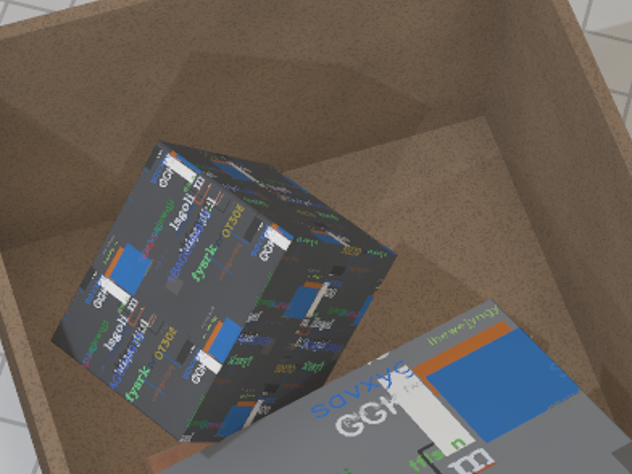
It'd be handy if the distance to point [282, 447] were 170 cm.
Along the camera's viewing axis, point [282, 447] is 94 cm out.
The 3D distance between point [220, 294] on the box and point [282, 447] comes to 7 cm.
